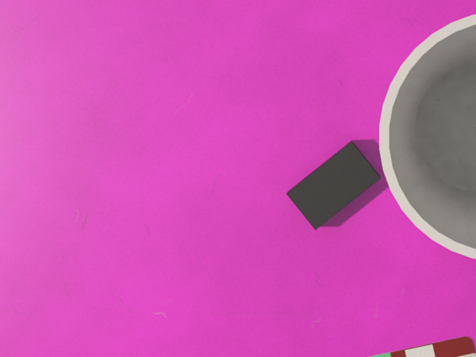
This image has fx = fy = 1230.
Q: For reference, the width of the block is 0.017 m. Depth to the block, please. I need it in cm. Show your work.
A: Physical size ≈ 1.7 cm (given)
Edges: (318, 167), (348, 203)
Apparent size = √((348 - 318)² + (203 - 167)²) = 47 px
Depth = focal length × physical size / apparent size = 1230 × 1.7 / 47 = 44.5 cm
